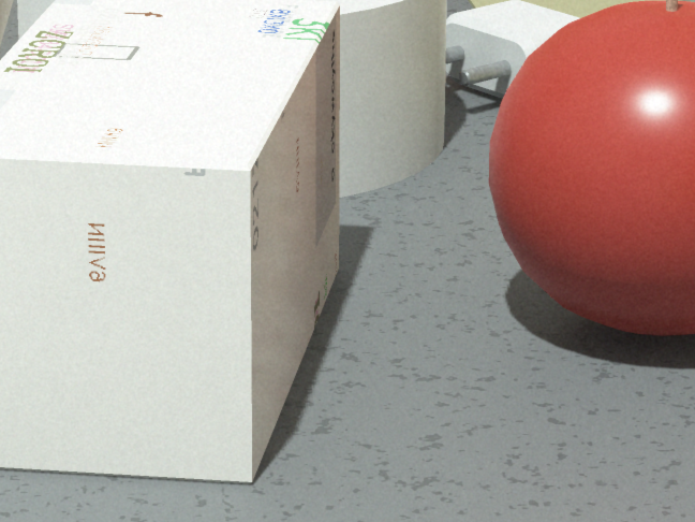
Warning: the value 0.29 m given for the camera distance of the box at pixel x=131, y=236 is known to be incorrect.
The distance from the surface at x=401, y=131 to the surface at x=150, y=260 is 0.19 m.
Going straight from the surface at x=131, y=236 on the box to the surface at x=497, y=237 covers 0.17 m.
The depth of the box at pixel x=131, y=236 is 0.54 m.
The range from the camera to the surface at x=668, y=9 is 0.61 m.
